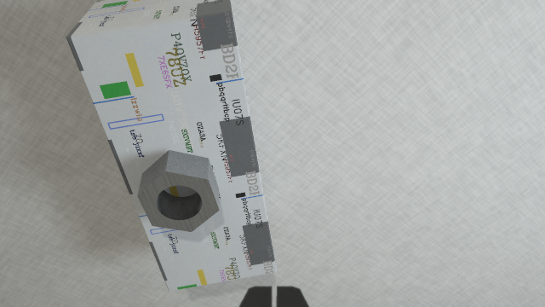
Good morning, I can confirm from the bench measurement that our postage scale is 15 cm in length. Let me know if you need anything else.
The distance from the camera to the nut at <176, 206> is 24 cm.
